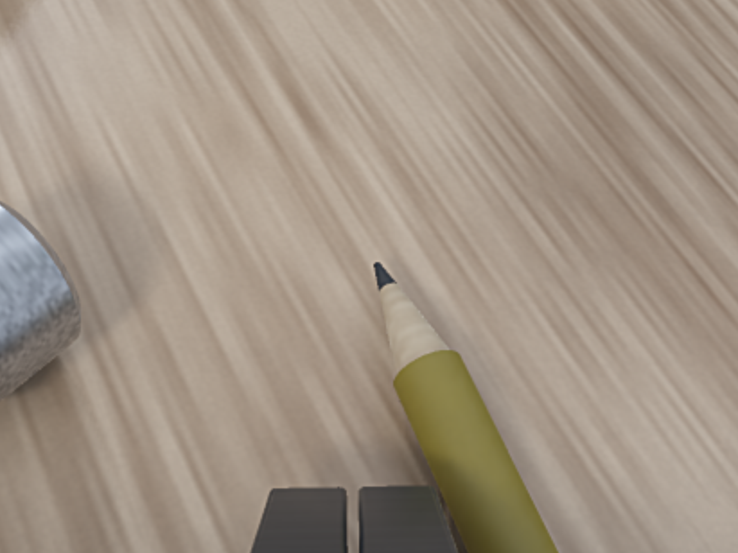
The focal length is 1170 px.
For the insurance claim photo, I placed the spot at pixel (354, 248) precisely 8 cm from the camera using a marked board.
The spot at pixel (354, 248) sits 8 cm from the camera.
